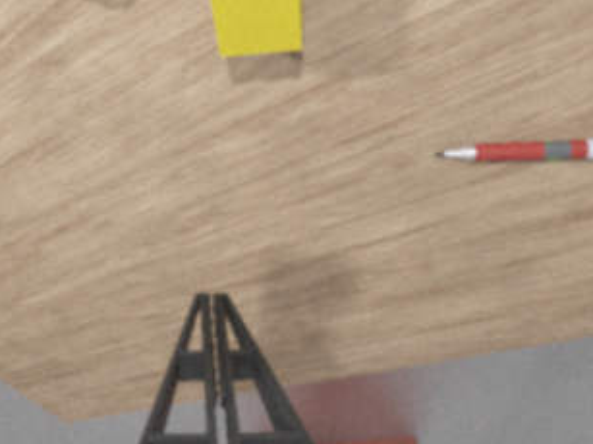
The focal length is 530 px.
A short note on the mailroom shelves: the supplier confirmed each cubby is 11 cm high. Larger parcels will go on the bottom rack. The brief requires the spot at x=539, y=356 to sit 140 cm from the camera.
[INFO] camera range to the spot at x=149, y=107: 42.9 cm
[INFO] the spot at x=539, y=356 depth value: 187.2 cm
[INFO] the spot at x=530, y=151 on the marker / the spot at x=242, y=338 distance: 35.7 cm
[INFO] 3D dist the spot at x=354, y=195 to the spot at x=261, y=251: 11.9 cm
